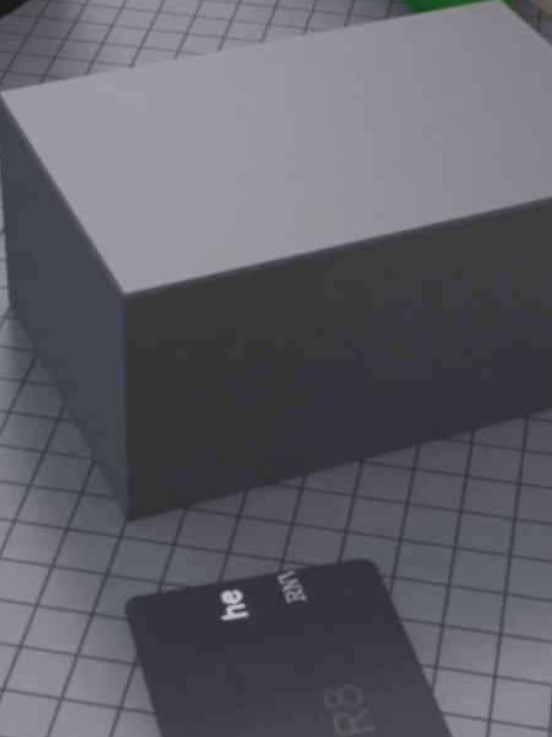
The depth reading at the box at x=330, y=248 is 401 mm.
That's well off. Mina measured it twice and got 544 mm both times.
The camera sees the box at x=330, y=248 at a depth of 544 mm.
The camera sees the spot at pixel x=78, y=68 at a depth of 787 mm.
